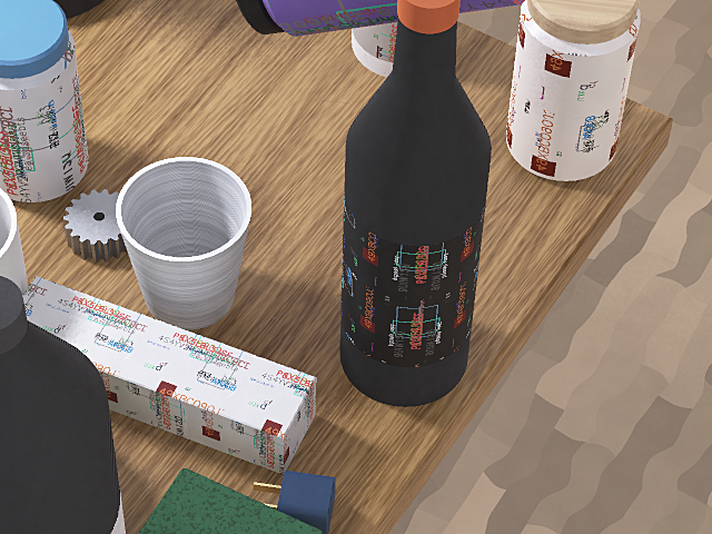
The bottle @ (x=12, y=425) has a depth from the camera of 34 inches.
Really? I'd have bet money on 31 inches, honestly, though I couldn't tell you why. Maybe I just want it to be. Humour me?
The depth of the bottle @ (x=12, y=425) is 34 inches.
